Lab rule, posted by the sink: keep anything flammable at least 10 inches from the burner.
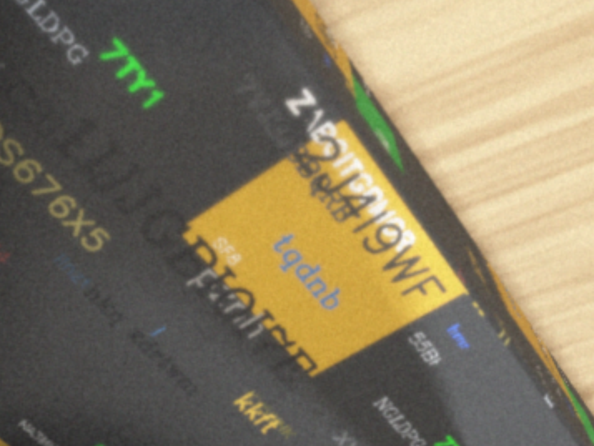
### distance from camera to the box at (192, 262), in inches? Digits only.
3

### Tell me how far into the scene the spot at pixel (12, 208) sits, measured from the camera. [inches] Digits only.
3

